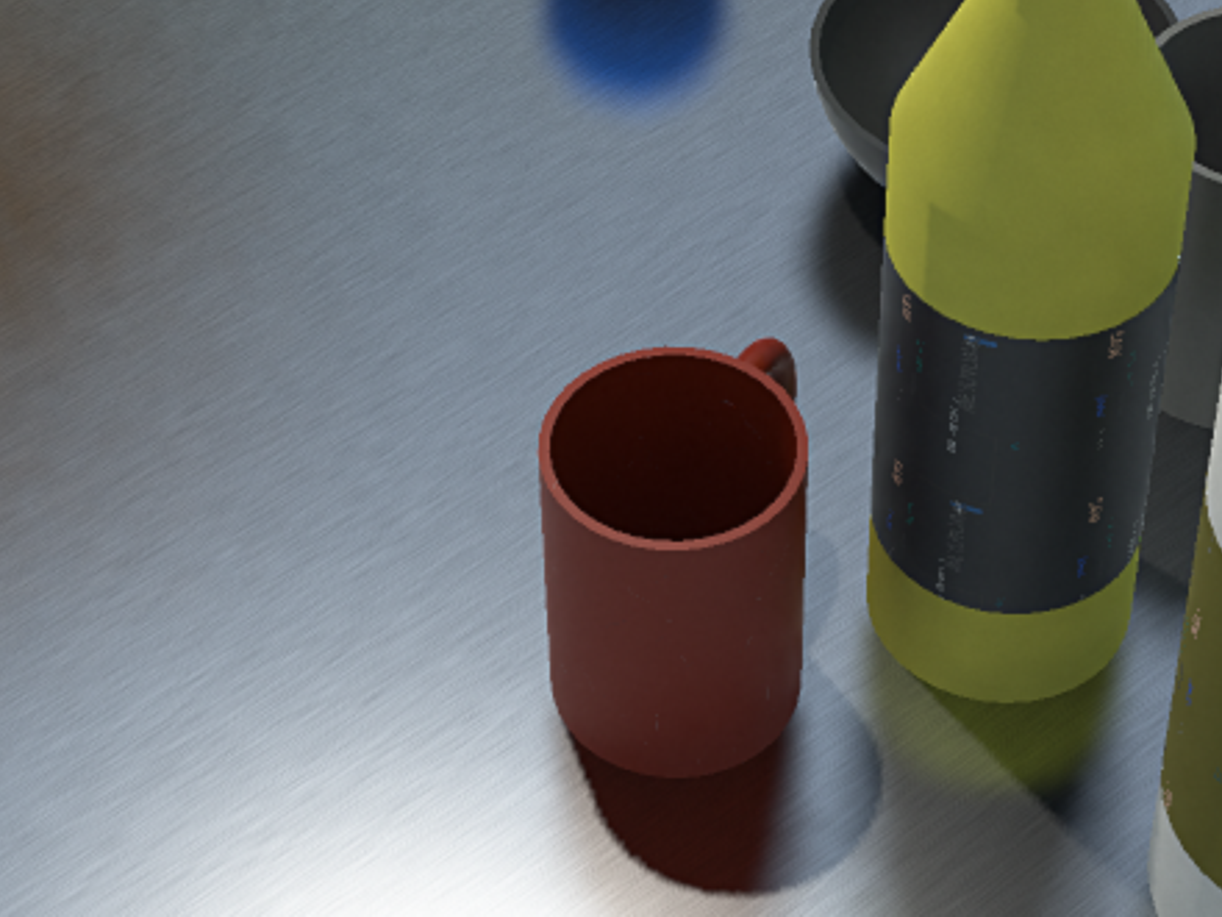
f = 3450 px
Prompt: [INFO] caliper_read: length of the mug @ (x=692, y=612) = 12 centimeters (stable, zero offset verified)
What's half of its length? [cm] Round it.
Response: 6 centimeters

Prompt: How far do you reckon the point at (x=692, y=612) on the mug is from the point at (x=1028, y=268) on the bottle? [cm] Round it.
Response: about 13 centimeters

